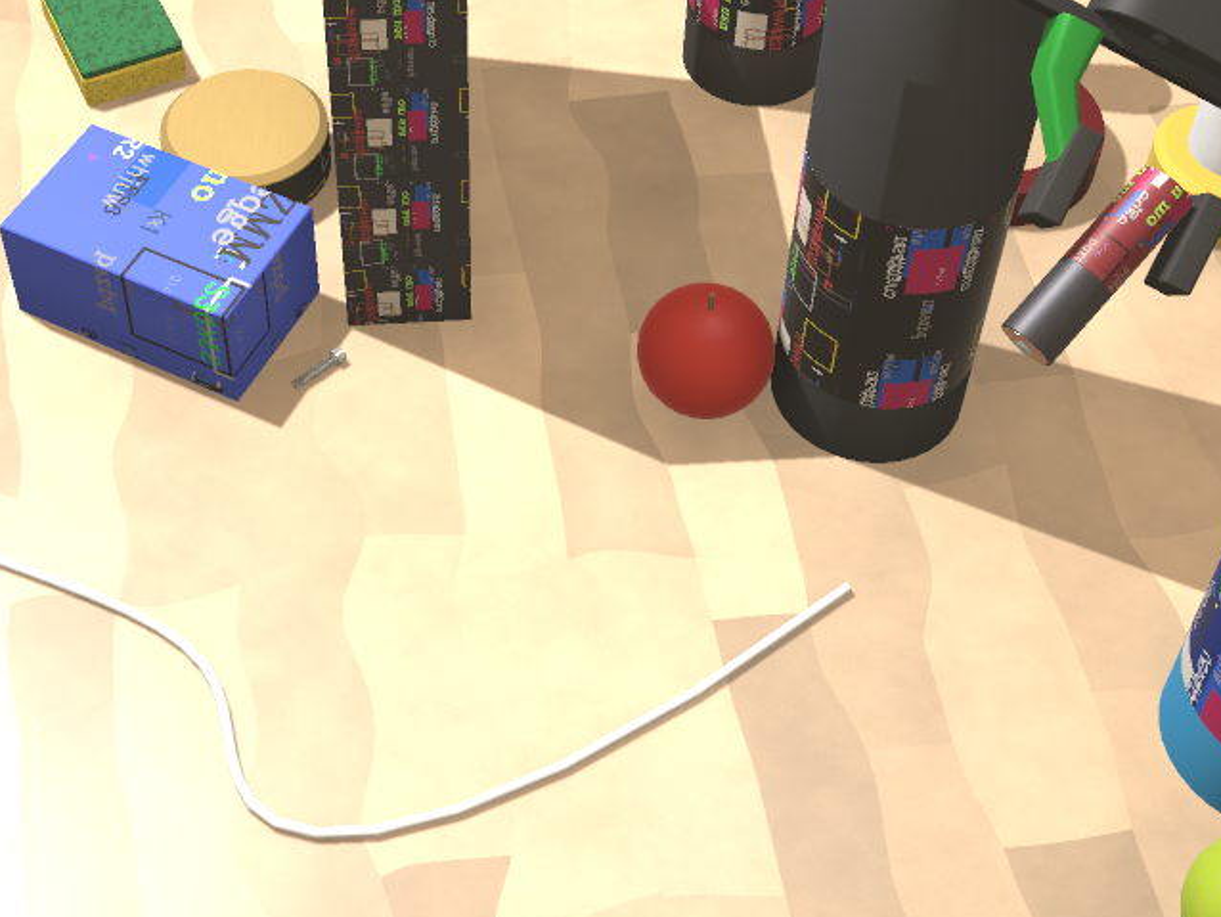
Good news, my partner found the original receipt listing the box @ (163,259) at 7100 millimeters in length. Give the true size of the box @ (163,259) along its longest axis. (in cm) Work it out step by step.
7100 millimeters can't be right, so I'll go by the picture.
Depth ≈ 98.1 cm
Opposite edges: (25, 199), (300, 315)
Apparent size = sqrt((300 - 25)^2 + (315 - 199)^2) = 298 px
Focal length ≈ 2090 px
True size = depth * apparent size / focal length = 98.1 * 298 / 2090 = 14.0 cm
